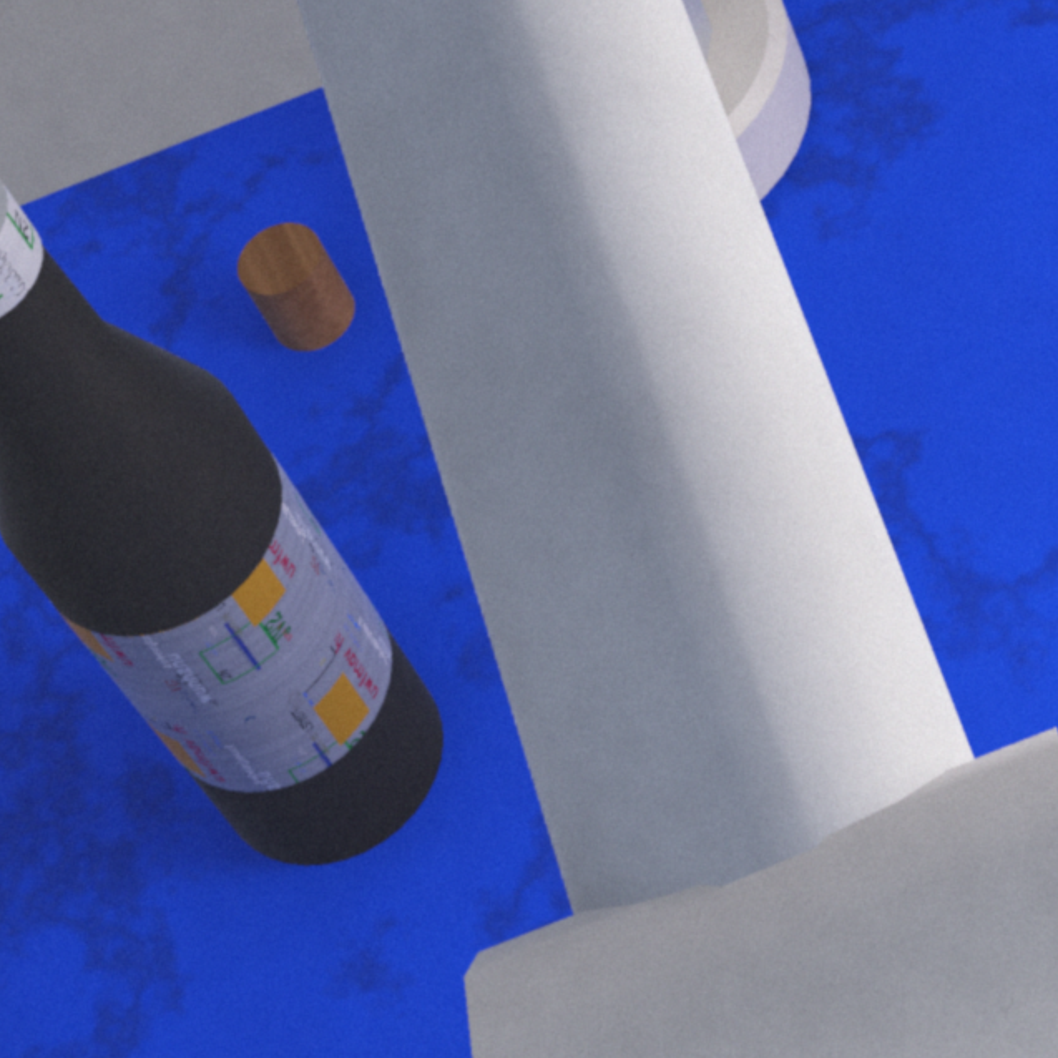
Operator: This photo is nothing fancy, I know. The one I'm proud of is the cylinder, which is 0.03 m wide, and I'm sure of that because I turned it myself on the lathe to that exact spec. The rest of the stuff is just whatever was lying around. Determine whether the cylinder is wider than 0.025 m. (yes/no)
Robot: yes
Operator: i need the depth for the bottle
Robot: 0.967 m.
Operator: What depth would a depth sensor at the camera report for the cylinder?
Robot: That's 1.201 m.
